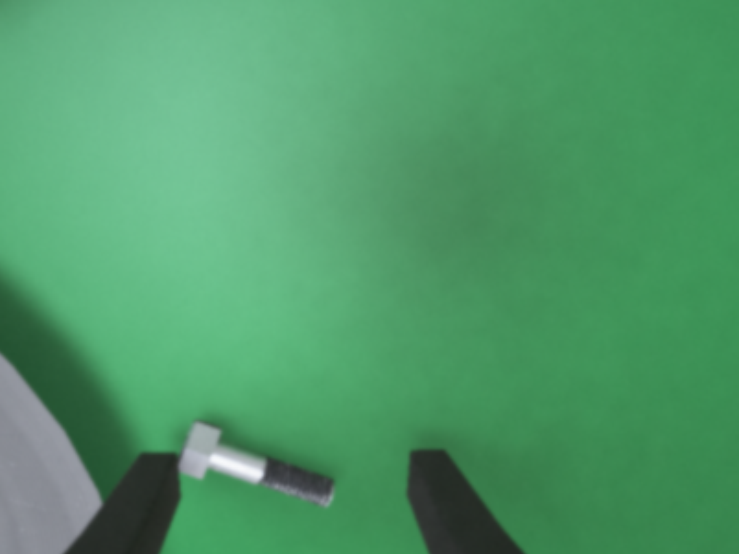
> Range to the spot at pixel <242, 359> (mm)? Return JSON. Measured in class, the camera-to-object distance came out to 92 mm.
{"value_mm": 92}
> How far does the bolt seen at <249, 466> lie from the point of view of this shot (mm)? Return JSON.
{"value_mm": 90}
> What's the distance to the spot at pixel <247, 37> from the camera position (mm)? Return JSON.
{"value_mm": 77}
